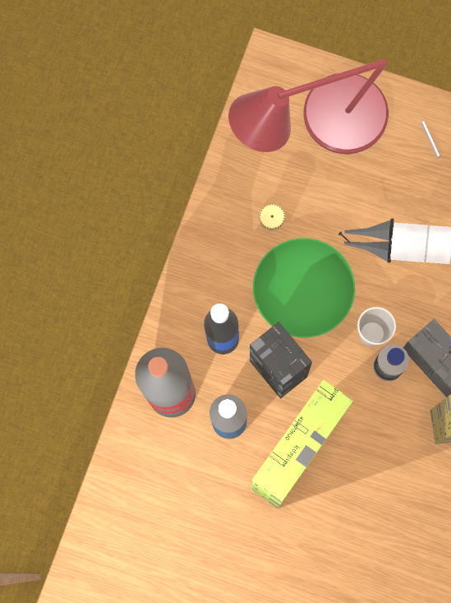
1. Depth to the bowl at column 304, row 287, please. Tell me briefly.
Maybe 6.7 feet.
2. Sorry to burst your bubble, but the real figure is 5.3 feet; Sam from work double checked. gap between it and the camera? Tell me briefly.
The stated value is 5.3 feet.
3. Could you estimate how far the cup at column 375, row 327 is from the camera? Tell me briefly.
That's 5.2 feet.
